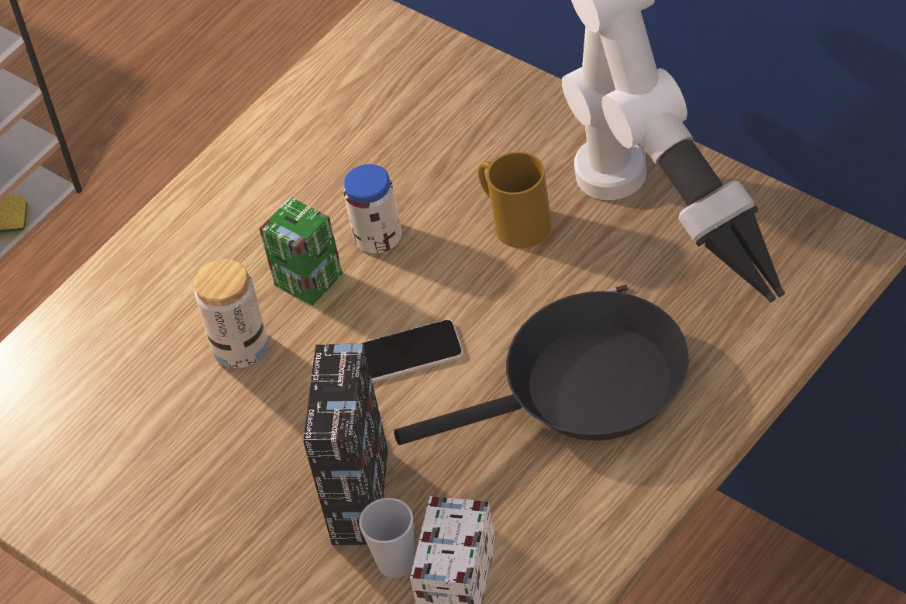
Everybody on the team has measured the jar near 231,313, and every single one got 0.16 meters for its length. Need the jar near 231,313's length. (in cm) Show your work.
Actual size ≈ 16.0 cm (as stated)
Answer: 16.0 cm
